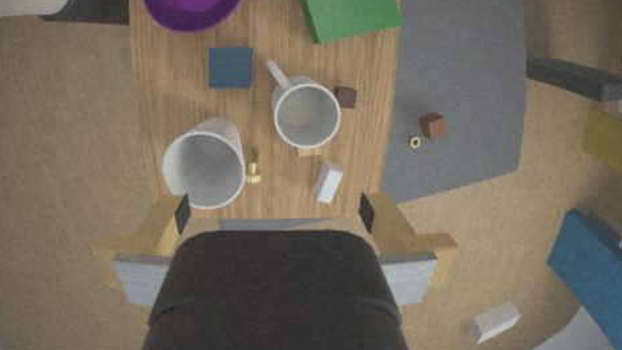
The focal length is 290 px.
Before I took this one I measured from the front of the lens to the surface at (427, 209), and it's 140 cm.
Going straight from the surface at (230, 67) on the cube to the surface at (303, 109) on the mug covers 12 cm.
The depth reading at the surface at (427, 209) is 140 cm.
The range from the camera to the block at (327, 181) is 41 cm.
